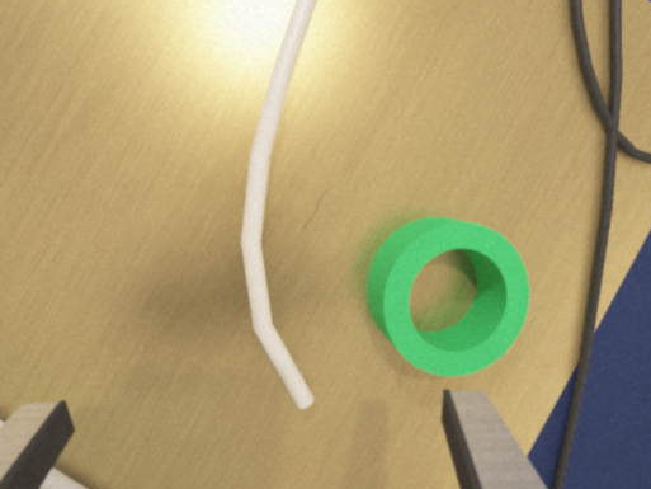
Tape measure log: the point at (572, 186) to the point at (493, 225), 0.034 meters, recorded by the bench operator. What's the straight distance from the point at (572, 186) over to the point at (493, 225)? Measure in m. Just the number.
0.034
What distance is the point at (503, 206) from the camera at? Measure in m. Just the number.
0.166
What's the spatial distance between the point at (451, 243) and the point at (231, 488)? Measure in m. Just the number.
0.108
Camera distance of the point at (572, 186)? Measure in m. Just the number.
0.17
